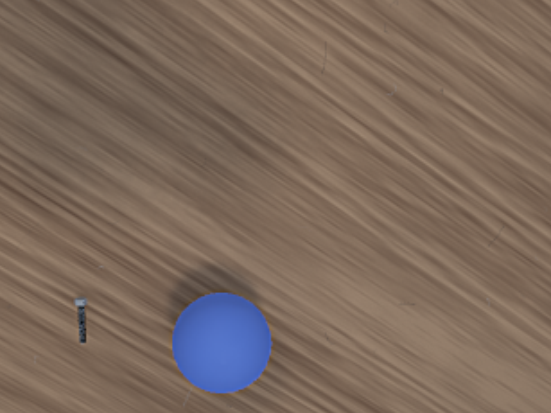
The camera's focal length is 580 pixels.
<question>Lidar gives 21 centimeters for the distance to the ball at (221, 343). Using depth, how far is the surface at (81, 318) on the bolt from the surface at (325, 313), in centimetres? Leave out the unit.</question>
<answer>10.6</answer>
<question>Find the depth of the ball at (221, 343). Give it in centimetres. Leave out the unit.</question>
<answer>21</answer>
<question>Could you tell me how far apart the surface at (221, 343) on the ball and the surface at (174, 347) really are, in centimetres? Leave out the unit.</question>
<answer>2.2</answer>
